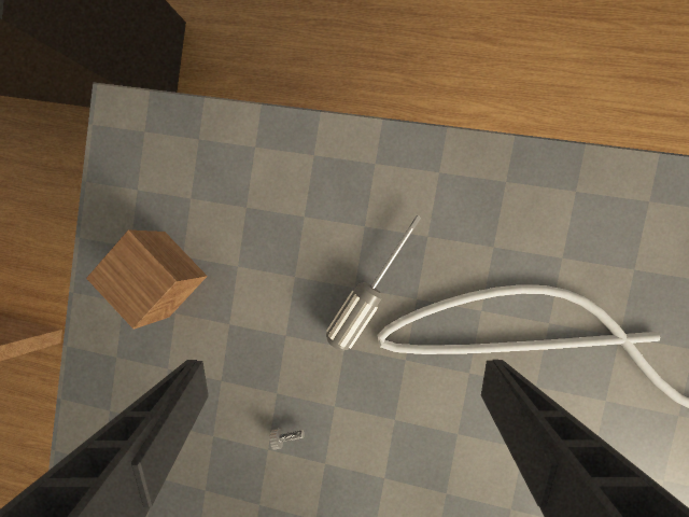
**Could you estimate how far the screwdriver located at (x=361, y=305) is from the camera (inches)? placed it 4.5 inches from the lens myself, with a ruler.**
4.5 inches.

